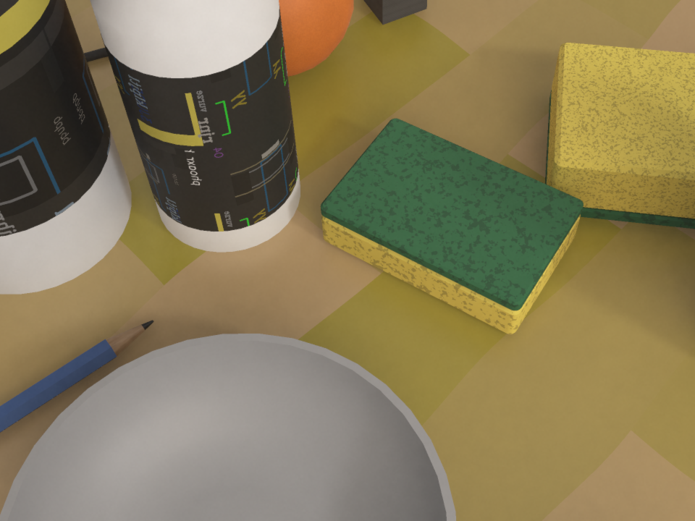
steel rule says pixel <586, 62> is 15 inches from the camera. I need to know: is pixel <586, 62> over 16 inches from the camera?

No

